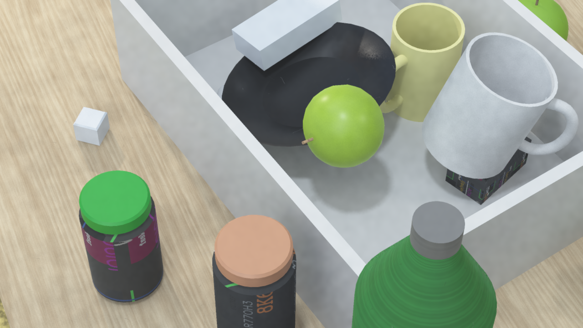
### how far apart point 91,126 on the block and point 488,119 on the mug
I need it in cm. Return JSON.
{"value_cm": 37}

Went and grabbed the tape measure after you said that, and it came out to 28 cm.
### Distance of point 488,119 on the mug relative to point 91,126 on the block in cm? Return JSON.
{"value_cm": 28}

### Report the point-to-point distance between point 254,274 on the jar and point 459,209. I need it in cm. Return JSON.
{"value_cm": 21.3}

